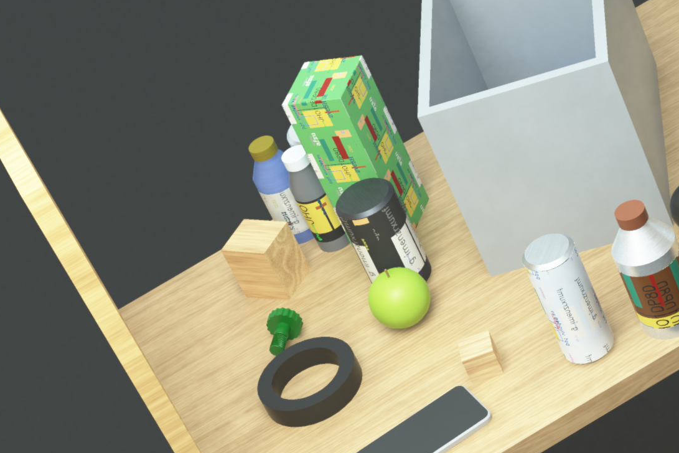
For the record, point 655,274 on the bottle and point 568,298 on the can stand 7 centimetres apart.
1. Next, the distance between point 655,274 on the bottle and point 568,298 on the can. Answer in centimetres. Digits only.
7
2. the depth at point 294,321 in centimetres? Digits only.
204
